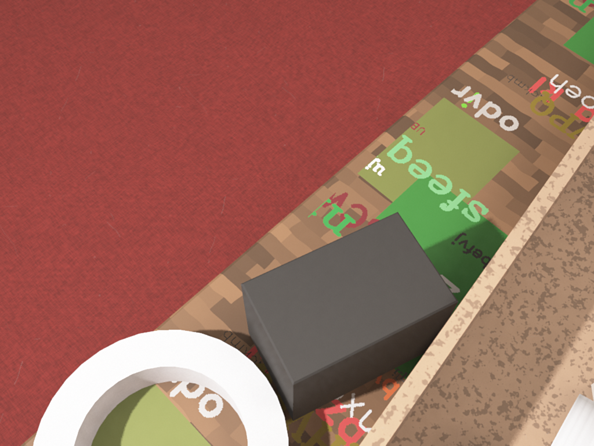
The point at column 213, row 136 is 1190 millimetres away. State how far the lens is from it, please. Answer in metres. 1.19
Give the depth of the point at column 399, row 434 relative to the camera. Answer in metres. 0.322
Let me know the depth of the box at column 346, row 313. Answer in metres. 0.287
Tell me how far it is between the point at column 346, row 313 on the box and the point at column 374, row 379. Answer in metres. 0.066
